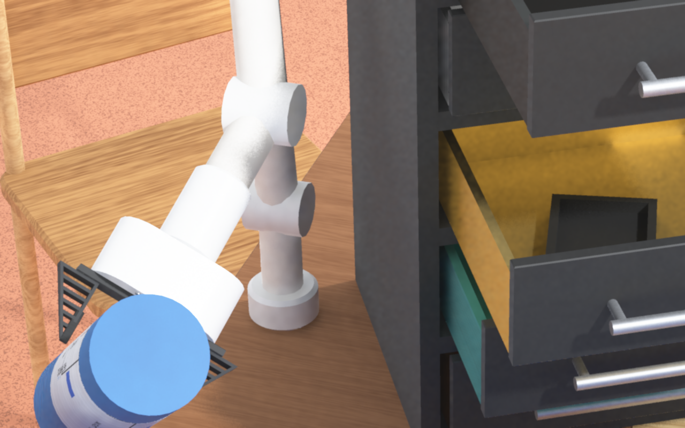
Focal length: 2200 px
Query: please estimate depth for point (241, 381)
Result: Approximately 2.04 m.
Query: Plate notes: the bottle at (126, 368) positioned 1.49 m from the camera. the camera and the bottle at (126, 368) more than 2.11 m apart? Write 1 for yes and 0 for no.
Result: 0
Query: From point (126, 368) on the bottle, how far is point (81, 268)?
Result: I get 0.17 m.
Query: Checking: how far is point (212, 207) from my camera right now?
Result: 1.67 m from the camera.
